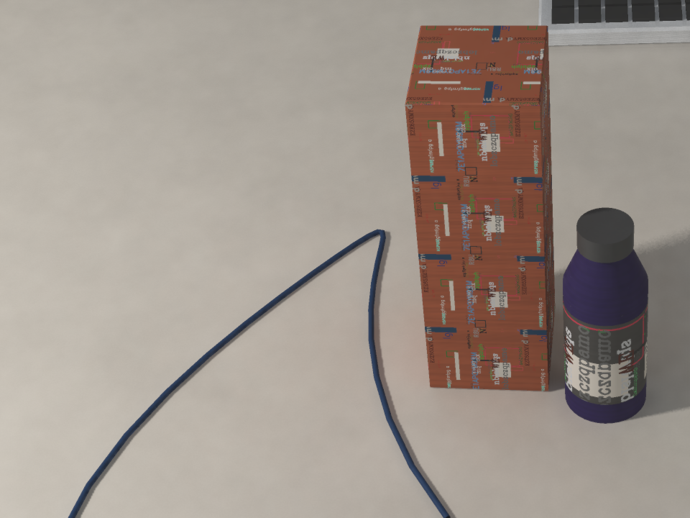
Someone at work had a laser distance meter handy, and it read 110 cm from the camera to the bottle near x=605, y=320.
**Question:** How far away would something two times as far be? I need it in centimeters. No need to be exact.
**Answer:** 220 cm.

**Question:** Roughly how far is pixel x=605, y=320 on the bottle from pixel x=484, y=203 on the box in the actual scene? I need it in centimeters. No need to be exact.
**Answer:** 10 cm.

